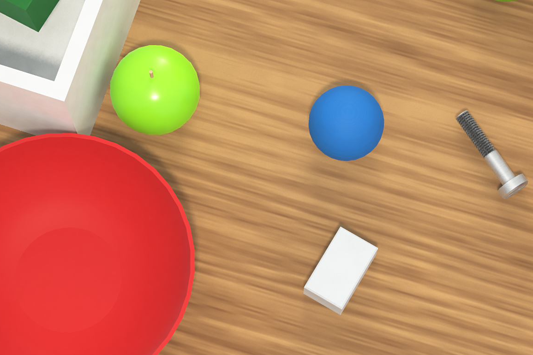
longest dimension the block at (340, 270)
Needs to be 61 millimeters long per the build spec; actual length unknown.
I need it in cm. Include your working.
Depth ≈ 112.4 cm
Edge pixels: (320, 303), (359, 237)
Size in the image = √((359 − 320)² + (303 − 237)²) = 77 px
Focal length ≈ 1520 px
Actual size = depth × size in the image ÷ focal length = 112.4 × 77 ÷ 1520 = 5.7 cm
